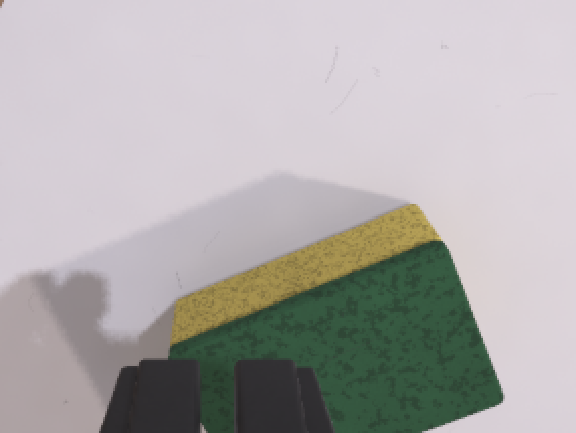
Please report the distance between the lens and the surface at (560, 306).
~27.9cm

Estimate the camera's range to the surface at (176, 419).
~9.7cm

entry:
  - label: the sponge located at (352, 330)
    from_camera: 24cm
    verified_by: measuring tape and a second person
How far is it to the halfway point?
12cm

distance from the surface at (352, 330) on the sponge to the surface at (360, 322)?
~0.3cm

